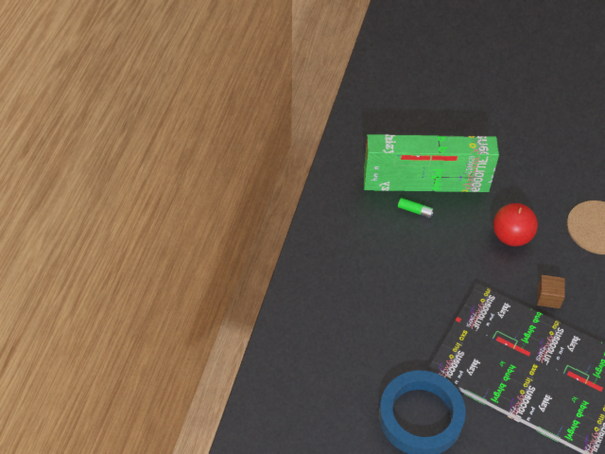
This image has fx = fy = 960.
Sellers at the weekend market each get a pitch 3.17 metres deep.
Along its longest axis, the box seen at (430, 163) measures 0.19 metres.
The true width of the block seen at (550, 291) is 0.03 metres.
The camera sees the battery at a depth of 1.4 metres.
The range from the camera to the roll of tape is 1.23 metres.
